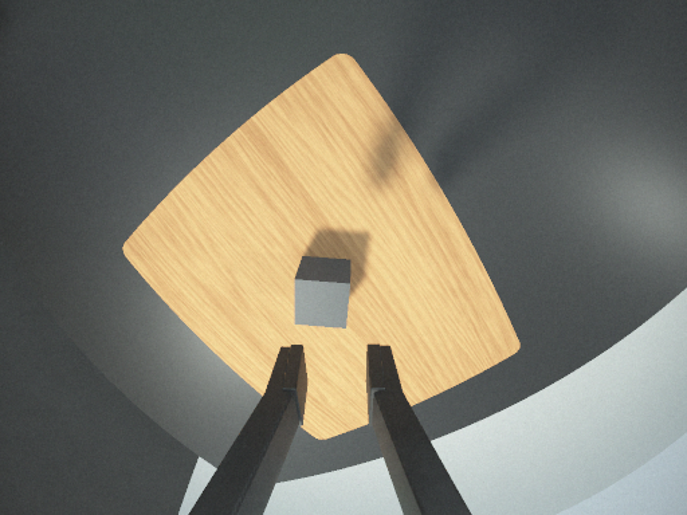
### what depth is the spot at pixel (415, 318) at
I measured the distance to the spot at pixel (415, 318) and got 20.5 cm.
20.5 cm

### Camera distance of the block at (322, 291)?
16.6 cm

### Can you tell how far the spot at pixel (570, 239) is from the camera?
17.8 cm

